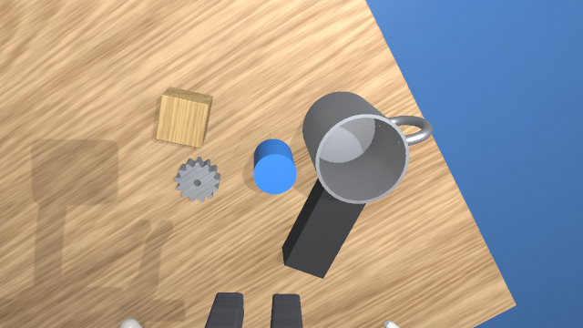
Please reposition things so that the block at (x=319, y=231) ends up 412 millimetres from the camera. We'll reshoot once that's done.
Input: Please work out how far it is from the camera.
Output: ~452 millimetres
